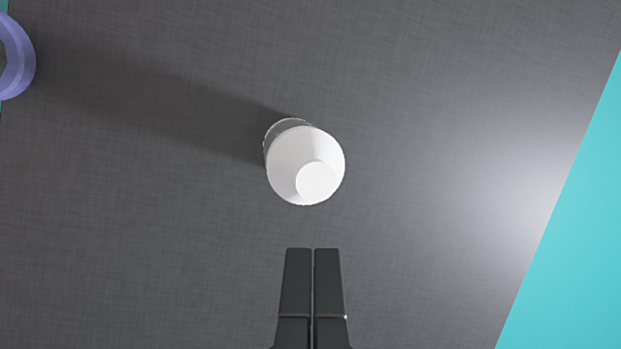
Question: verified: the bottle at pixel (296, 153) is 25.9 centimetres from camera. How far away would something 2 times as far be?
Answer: 51.8 centimetres

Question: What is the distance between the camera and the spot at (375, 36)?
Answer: 37.8 centimetres

